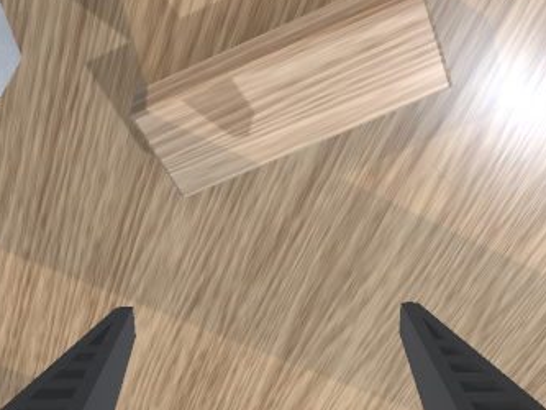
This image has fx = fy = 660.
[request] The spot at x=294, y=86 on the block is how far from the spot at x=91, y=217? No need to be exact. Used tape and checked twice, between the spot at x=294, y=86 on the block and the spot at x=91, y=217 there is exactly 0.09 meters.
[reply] It's 0.09 meters, as stated.
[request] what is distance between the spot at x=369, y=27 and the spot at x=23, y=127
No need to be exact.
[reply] I get 0.11 meters.
